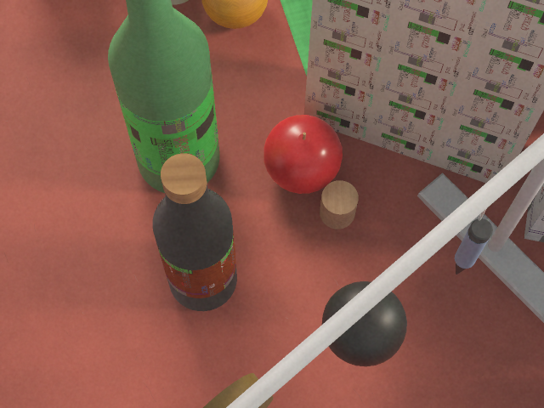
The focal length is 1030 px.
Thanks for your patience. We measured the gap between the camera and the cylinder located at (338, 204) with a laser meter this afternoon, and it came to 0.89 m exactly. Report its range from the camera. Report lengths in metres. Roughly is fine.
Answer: 0.89 m, going by the figure you gave.
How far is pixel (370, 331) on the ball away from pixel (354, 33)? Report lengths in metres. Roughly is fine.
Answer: Straight line: 0.25 m.
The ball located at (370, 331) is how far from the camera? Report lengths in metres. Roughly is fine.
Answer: Depth: 0.66 m.
